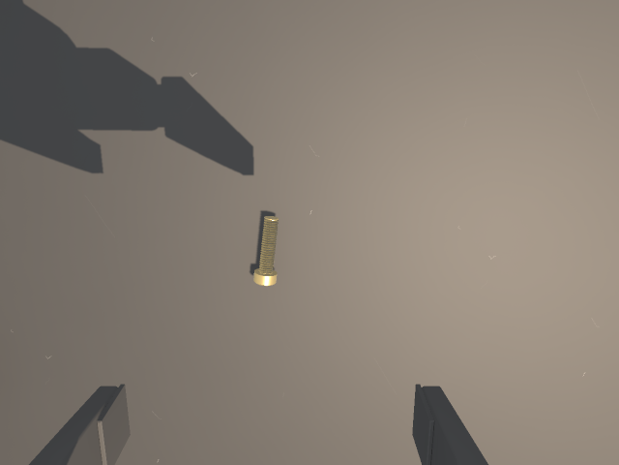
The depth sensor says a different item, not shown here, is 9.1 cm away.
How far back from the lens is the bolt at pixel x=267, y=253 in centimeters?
32.6

